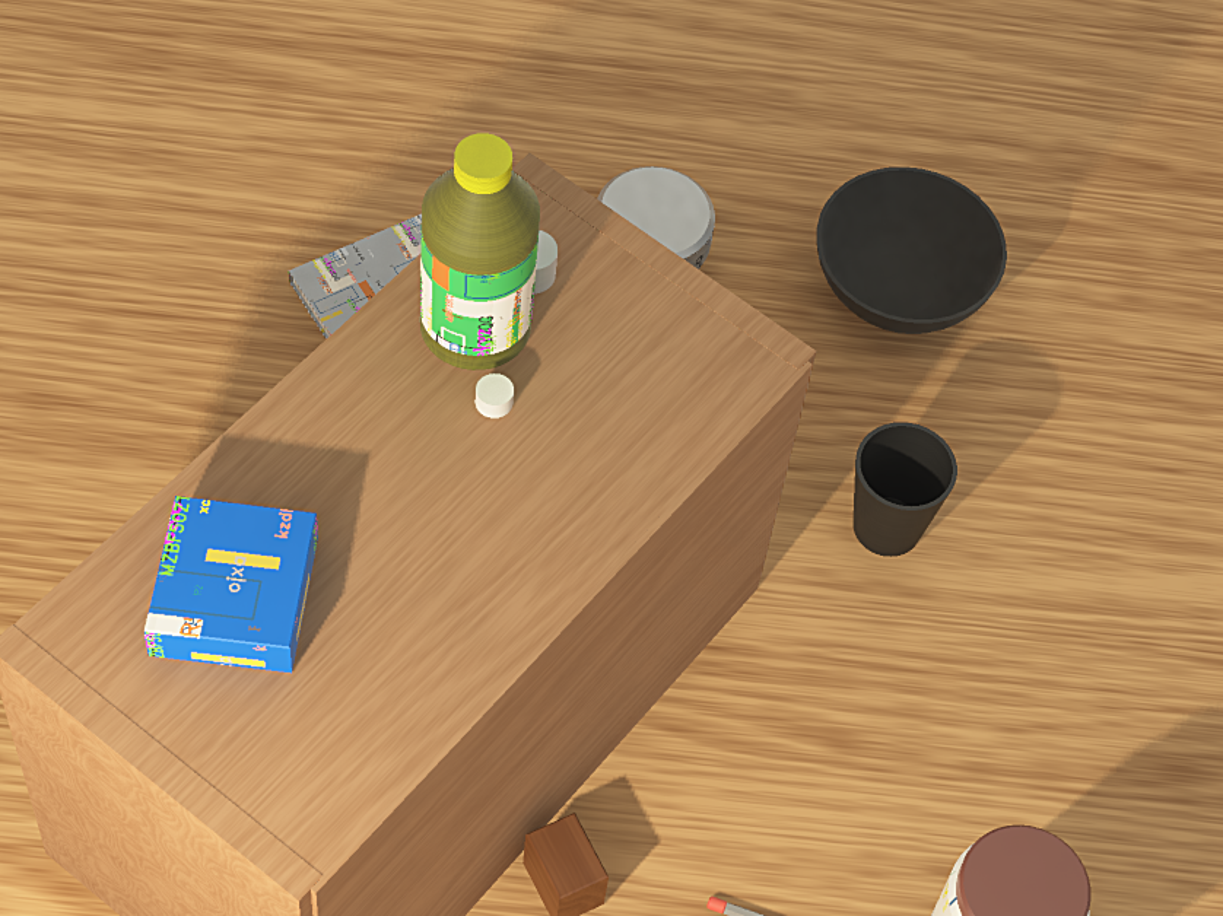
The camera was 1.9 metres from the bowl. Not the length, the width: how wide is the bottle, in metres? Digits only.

0.06

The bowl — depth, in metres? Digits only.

1.9

